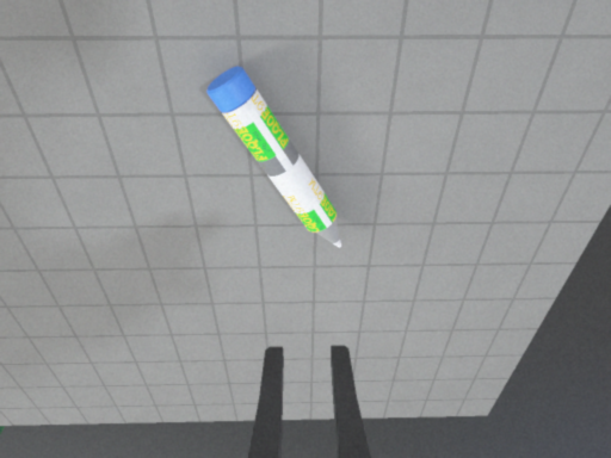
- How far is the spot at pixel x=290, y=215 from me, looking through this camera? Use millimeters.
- Along the camera's viewing axis, the spot at pixel x=290, y=215 is 245 millimetres out.
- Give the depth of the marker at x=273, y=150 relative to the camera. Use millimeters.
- The marker at x=273, y=150 has a depth from the camera of 197 millimetres.
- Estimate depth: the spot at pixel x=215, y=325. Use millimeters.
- The range from the camera to the spot at pixel x=215, y=325 is 309 millimetres.
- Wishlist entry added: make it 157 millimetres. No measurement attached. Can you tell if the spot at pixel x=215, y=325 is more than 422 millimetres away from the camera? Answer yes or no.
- no
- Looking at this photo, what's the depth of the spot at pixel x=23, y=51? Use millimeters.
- The depth at the spot at pixel x=23, y=51 is 184 millimetres.
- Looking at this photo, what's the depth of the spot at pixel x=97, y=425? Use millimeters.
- The camera is separated from the spot at pixel x=97, y=425 by 2094 millimetres.
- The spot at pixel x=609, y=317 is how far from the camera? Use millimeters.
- The depth of the spot at pixel x=609, y=317 is 1629 millimetres.
